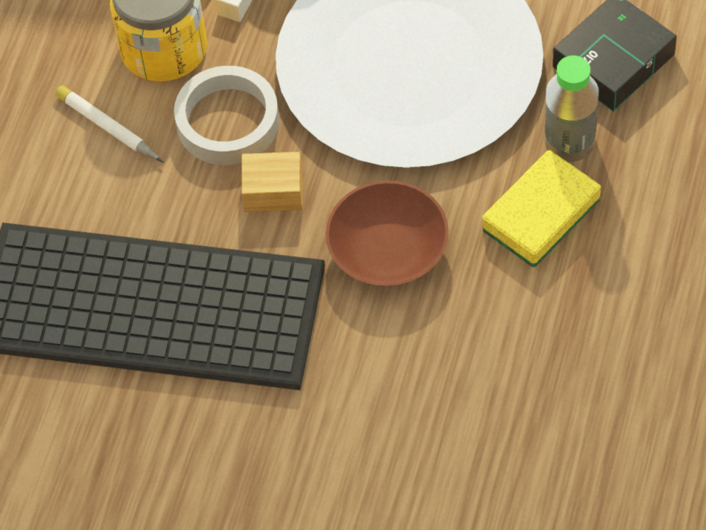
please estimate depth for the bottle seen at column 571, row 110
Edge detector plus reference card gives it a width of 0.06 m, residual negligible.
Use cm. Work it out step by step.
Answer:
Actual span = 6.0 cm, as given
Edges: (546, 107), (597, 109)
Span in pixels = √((597 - 546)² + (109 - 107)²) = 51 px
Focal length ≈ 2470 px
Distance = focal length × actual span / span in pixels = 2470 × 6.0 / 51 = 290.6 cm
